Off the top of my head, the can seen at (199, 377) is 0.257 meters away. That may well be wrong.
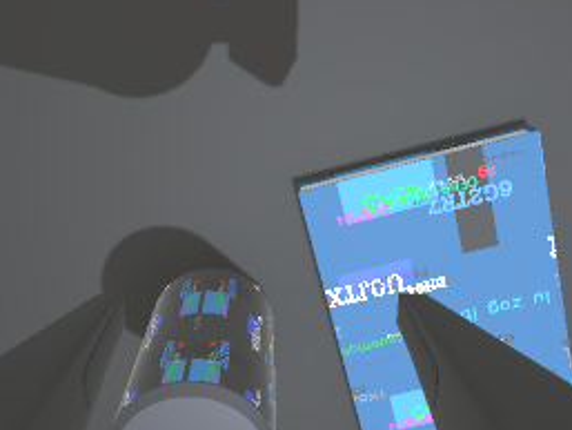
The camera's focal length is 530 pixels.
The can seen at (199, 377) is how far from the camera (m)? The can seen at (199, 377) sits about 0.232 meters away.
